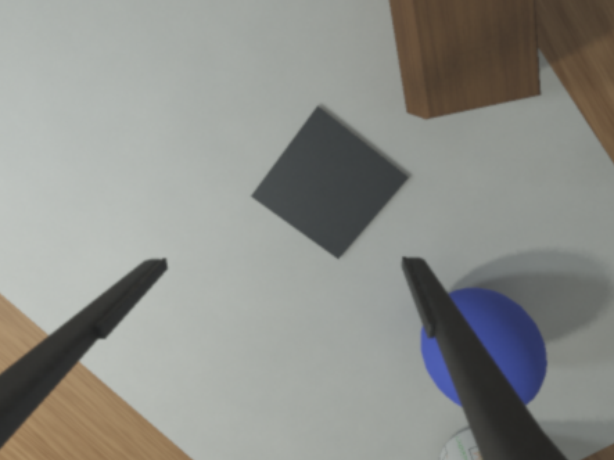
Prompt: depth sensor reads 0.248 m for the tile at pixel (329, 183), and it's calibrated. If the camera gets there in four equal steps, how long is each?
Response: 0.062 m.

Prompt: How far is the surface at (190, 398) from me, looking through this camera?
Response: About 0.338 m.

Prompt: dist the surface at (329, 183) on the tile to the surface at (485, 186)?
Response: About 0.11 m.

